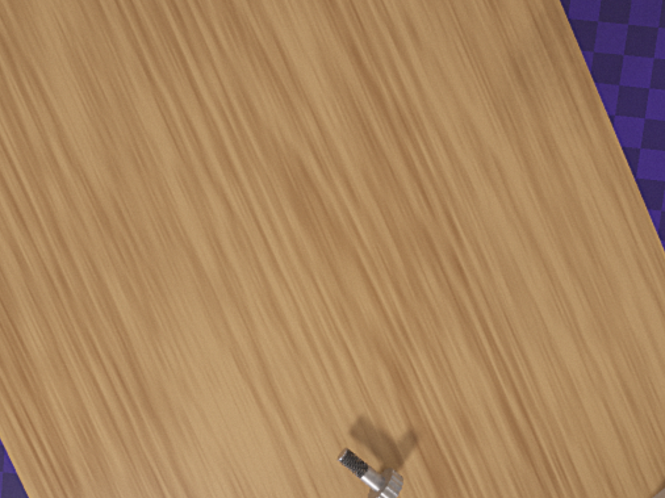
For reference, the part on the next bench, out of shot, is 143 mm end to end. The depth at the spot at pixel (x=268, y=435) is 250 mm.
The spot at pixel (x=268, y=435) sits 250 mm from the camera.
